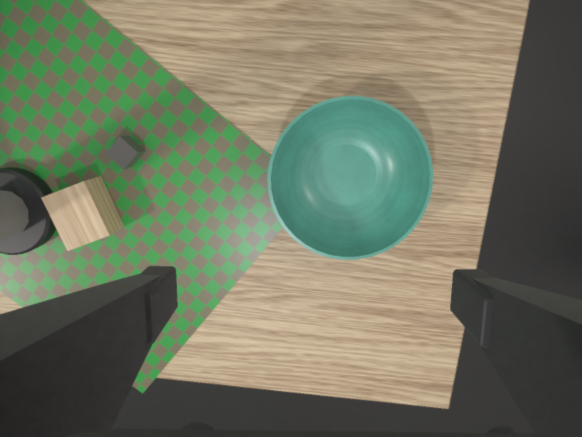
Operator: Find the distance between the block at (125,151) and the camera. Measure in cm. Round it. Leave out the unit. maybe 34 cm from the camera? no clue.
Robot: 44
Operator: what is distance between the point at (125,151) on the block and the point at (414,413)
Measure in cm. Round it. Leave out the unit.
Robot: 149
